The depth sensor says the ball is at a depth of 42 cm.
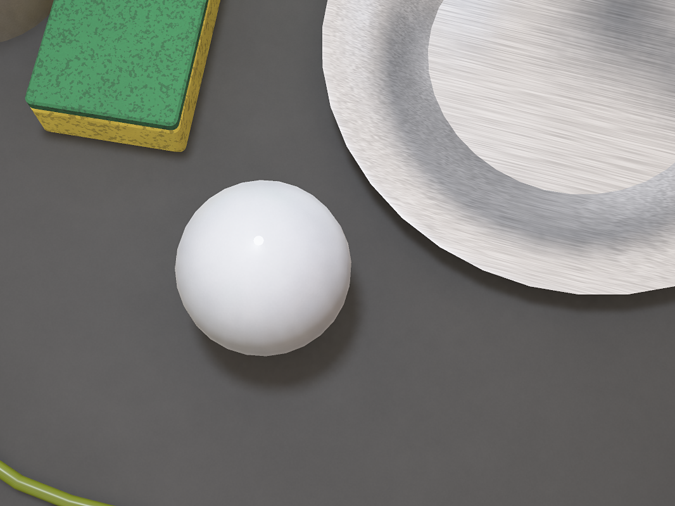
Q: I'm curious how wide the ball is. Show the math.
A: Depth = 42.0 cm (from the question)
Endpoints: (190, 316), (335, 219)
Apparent size = sqrt((335 - 190)^2 + (316 - 219)^2) = 174 px
Focal length: about 910 px
Real size = depth * apparent size / focal length = 42.0 * 174 / 910 = 8.0 cm
